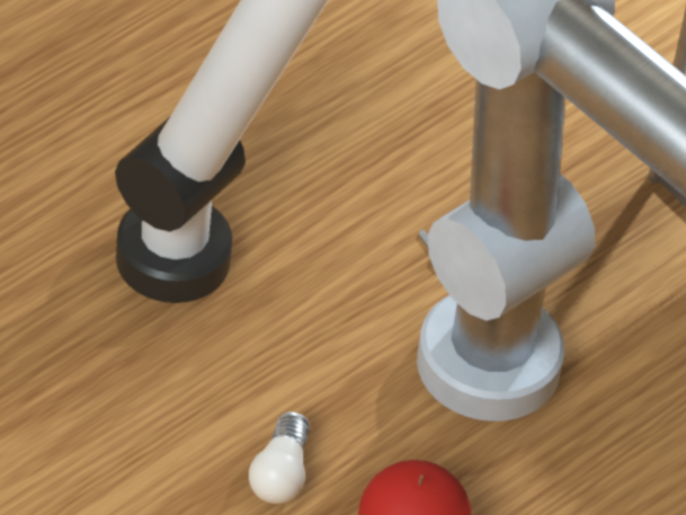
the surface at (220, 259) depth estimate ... 9.7 feet
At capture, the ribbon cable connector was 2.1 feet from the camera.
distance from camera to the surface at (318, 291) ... 9.8 feet
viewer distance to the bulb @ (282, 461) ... 9.2 feet
